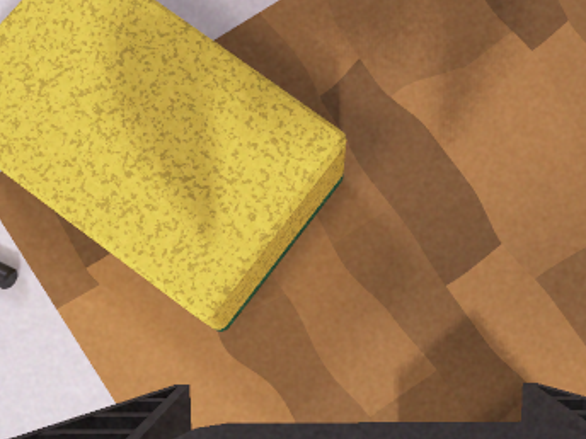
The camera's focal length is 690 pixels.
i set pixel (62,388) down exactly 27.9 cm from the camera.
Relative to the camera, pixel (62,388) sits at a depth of 27.9 cm.
